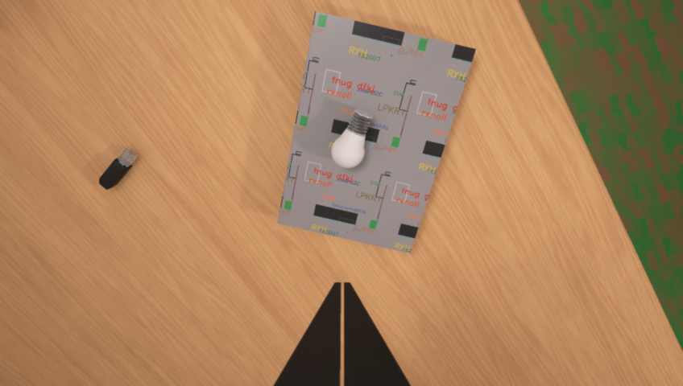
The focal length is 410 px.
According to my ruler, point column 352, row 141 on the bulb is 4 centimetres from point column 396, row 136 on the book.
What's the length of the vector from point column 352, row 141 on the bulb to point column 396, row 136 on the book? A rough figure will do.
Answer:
4 centimetres.
